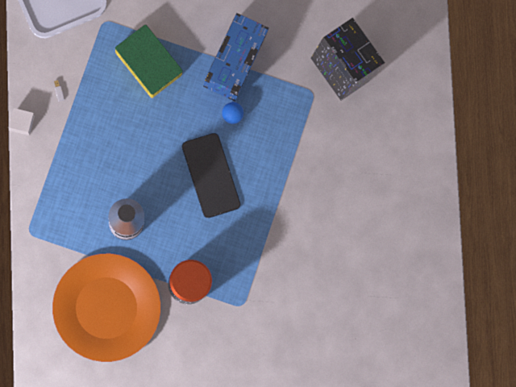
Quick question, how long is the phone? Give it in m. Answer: 0.15 meters, roughly.
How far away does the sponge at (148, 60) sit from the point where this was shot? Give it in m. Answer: 2.61 meters or so.
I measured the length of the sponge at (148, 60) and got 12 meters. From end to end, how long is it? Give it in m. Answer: 12 meters can't be right. It looks like about 0.12 meters.
